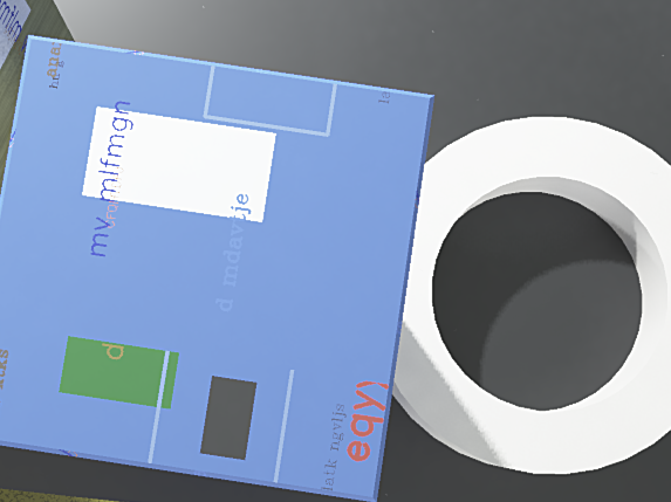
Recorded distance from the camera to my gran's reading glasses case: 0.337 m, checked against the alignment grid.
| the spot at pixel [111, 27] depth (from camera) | 0.382 m. |
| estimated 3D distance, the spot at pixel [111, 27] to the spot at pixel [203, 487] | 0.163 m. |
